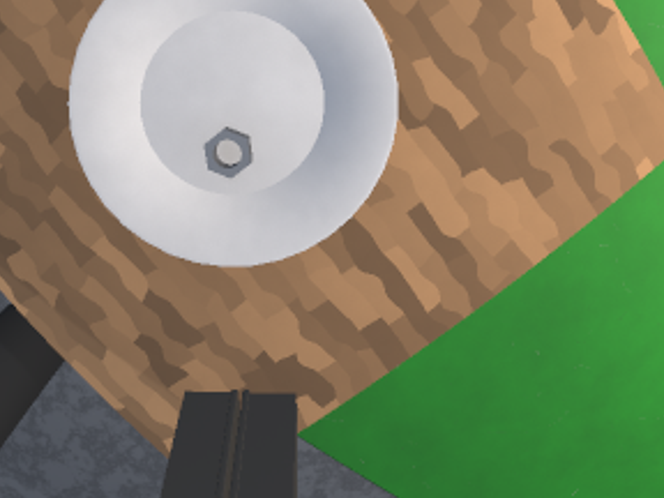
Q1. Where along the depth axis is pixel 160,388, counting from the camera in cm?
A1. 39.6

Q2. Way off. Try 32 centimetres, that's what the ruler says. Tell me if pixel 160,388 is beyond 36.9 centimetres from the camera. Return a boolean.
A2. false

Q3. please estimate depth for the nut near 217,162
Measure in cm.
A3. 27.1

